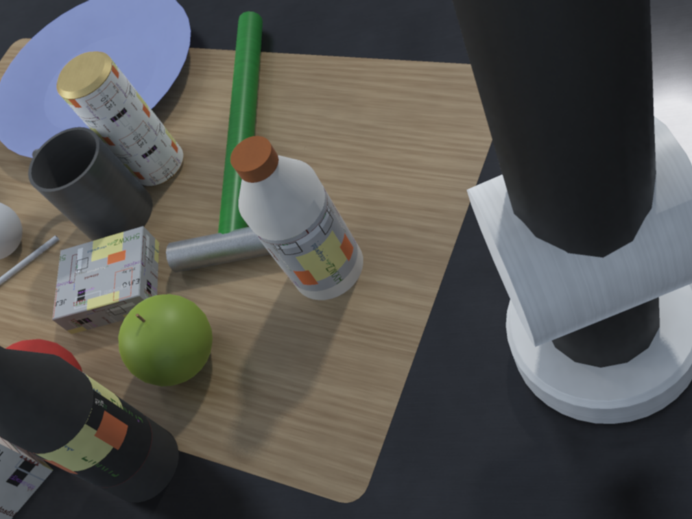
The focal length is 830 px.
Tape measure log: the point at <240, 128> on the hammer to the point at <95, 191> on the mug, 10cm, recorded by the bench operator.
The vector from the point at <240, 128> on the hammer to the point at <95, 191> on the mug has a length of 10cm.
